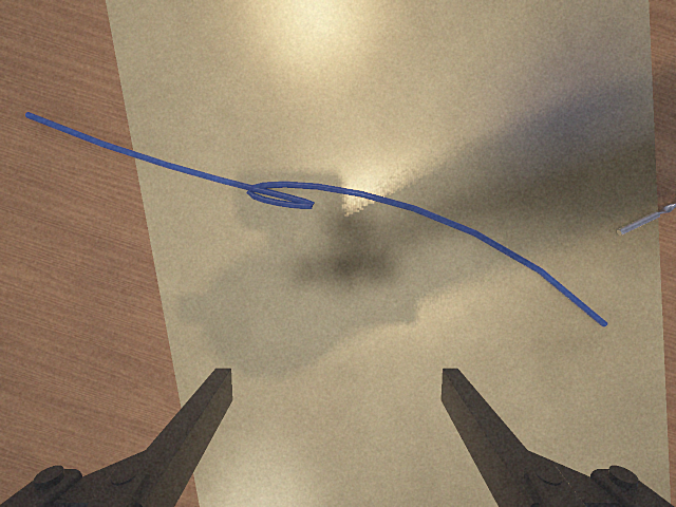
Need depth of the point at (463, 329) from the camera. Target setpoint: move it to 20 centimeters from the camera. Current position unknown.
22.7 centimeters

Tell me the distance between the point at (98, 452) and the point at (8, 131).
23.7 centimeters

